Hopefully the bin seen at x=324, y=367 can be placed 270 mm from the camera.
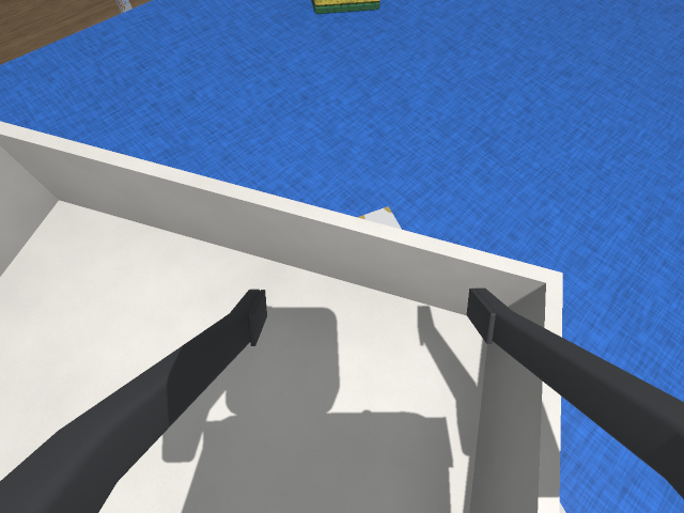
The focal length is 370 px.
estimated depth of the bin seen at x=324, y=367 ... 187 mm
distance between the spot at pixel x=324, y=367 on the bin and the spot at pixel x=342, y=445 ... 36 mm
